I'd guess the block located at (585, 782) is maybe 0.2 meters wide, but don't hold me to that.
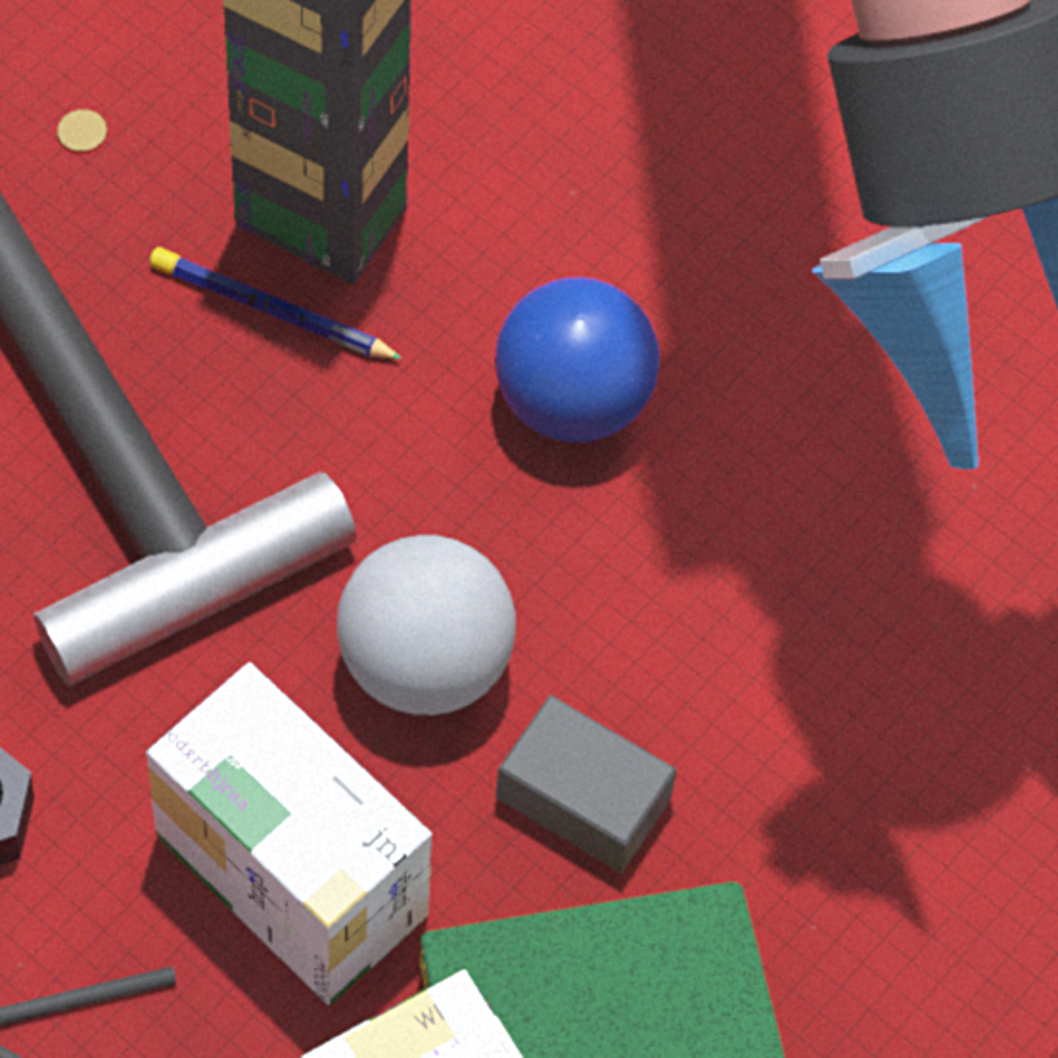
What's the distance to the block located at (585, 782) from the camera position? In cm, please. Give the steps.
Real size ~ 5.1 cm
Edges: (517, 741), (653, 823)
Size in the image = sqrt((653 - 517)**2 + (823 - 741)**2) = 159 px
Focal length ~ 3730 px
Depth = focal length * real size / size in the image = 3730 * 5.1 / 159 = 119.6 cm
